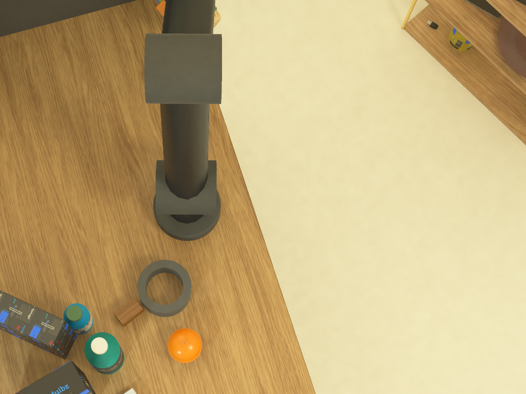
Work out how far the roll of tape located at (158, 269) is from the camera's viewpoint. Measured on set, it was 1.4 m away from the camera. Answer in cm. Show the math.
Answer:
Depth ≈ 140.0 cm (given)
There's nothing to calculate: the depth is 140.0 cm.
